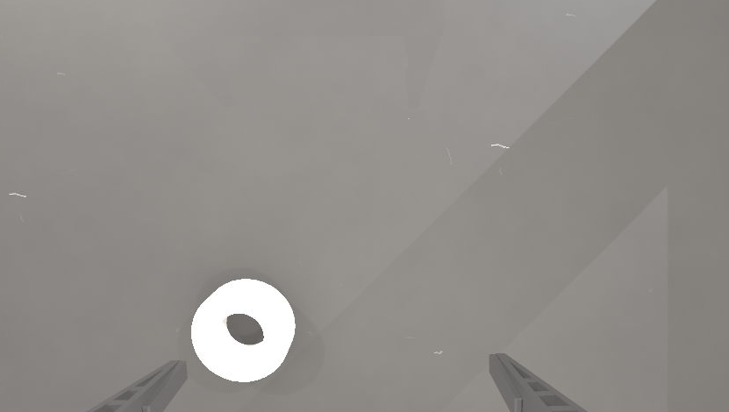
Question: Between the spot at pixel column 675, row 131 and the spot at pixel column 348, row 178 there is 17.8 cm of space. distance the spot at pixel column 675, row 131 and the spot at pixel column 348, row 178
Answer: 17.8 cm

